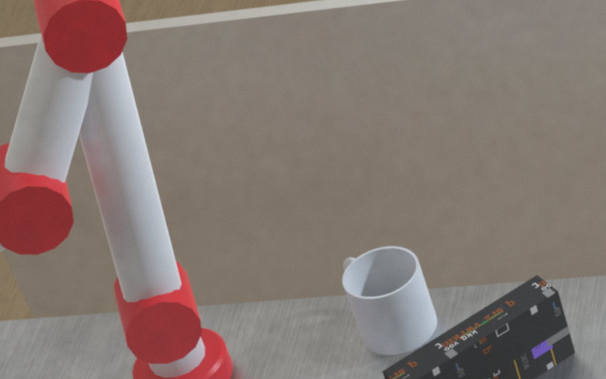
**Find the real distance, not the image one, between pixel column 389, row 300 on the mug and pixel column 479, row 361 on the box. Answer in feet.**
About 0.5 feet.

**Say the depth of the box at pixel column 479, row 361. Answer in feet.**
Looks like 7.8 feet.

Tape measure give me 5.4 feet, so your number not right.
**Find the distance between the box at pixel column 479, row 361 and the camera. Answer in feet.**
Using the given value, 5.4 feet.

